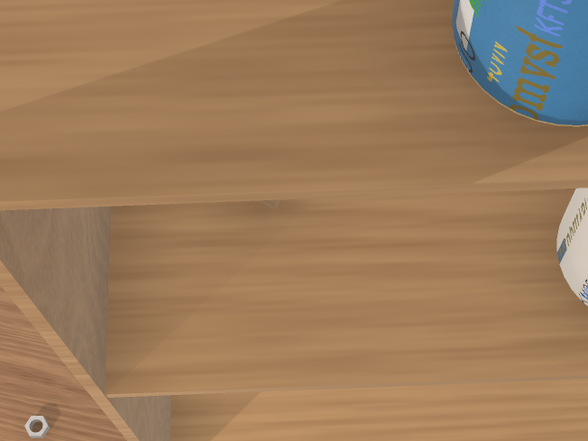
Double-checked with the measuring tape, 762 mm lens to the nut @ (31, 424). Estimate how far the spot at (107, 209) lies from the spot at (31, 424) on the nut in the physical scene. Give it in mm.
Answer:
~253 mm
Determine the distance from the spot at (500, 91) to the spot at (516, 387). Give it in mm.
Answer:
~461 mm
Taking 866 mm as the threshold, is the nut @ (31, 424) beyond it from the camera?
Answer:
no
